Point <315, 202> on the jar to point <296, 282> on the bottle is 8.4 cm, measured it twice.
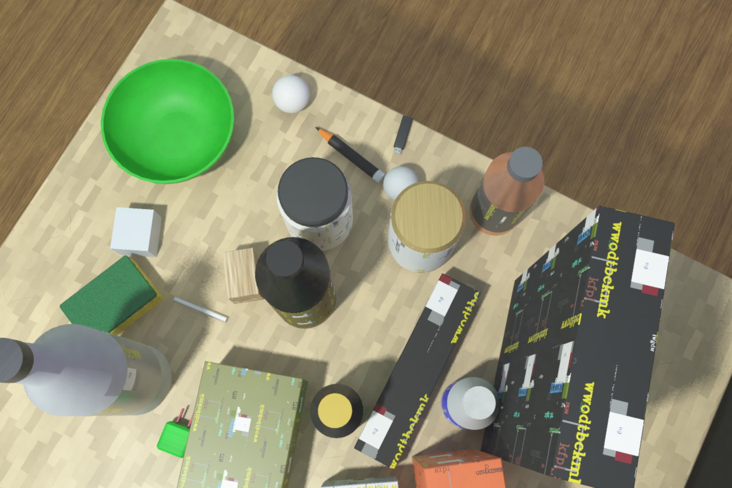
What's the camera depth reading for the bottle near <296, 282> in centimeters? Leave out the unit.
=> 45.5
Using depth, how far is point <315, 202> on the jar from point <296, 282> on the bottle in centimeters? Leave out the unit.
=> 8.4
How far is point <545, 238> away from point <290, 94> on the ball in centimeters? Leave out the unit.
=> 23.9
